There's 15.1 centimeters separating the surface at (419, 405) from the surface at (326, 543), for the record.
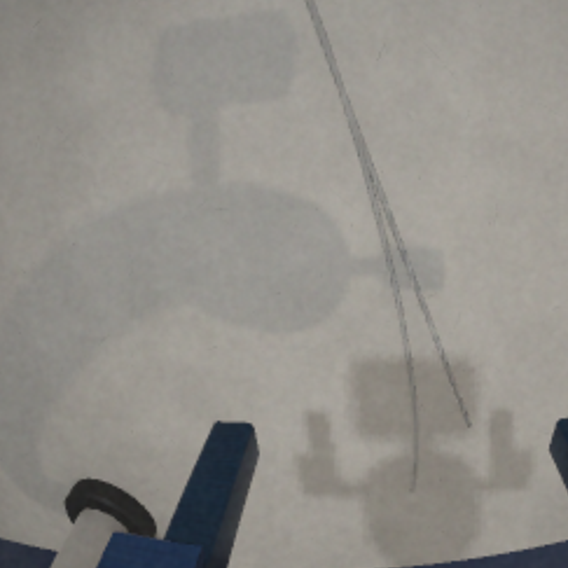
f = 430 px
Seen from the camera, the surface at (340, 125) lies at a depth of 19.1 centimeters.
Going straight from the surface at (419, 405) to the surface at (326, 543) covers 15.1 centimeters.
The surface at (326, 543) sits 29.3 centimeters from the camera.
